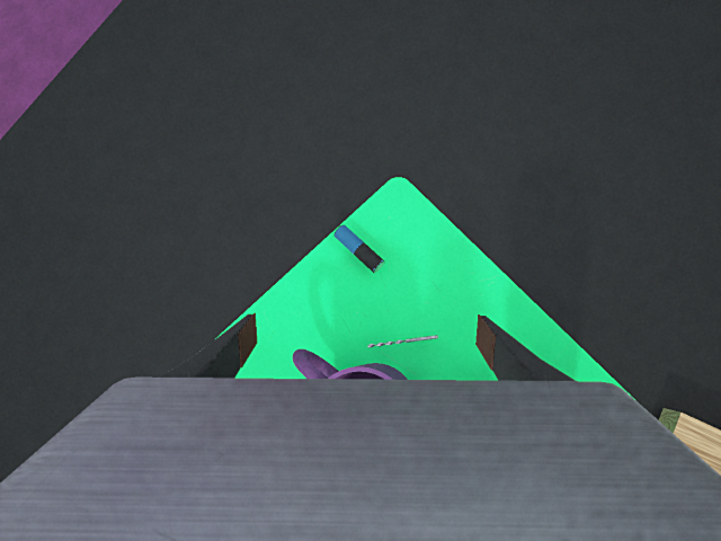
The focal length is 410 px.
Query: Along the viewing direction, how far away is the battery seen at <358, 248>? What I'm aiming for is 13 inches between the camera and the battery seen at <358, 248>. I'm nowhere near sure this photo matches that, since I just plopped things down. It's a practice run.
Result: 13.8 inches
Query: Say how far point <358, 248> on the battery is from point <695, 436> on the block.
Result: 10.9 inches
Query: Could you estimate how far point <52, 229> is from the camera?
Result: 16.8 inches
